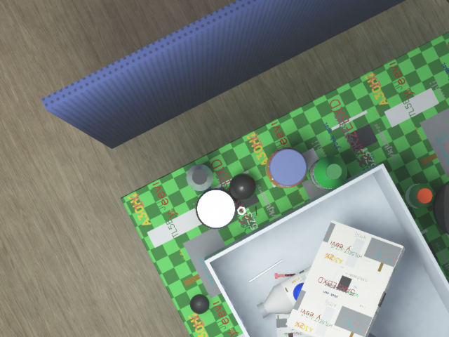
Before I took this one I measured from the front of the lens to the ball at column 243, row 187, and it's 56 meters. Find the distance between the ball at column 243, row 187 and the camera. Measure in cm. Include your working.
56 meters can't be right, so I'll go by the picture.
Actual size ~ 5.5 cm
Edge pixels: (229, 187), (256, 187)
Size in the image = 256 - 229 = 27 px
Focal length ~ 1290 px
Depth = focal length * actual size / size in the image = 1290 * 5.5 / 27 = 262.8 cm
